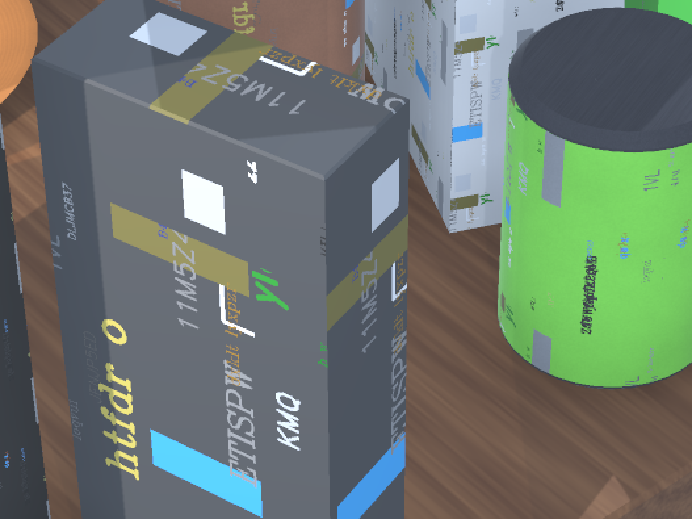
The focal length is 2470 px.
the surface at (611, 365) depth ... 82.2 centimeters.
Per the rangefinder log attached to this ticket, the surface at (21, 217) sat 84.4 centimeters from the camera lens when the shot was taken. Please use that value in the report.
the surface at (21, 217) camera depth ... 84.4 centimeters.
